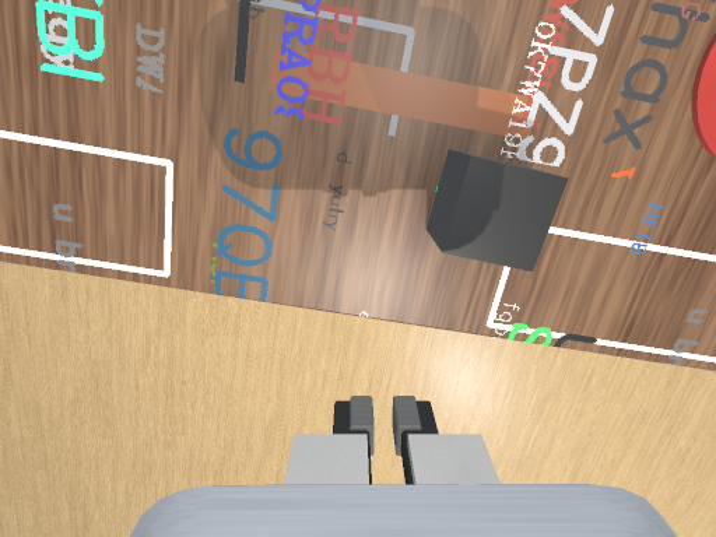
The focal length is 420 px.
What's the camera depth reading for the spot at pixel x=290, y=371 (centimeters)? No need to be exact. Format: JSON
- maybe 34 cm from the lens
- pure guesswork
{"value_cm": 114}
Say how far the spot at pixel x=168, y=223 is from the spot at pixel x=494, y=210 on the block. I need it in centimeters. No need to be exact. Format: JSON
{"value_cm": 18}
